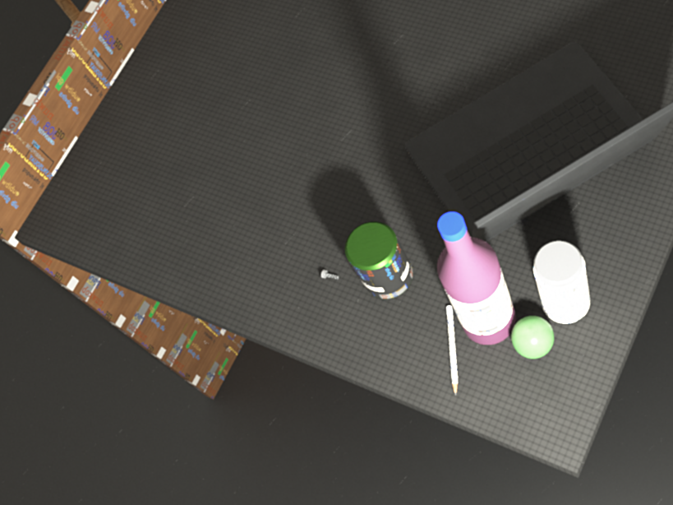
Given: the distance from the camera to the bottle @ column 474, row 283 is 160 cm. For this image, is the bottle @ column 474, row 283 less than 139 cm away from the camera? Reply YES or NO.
NO

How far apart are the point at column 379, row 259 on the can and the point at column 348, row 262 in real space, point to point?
In the real scene, the point at column 379, row 259 on the can and the point at column 348, row 262 are separated by 19 cm, point to point.

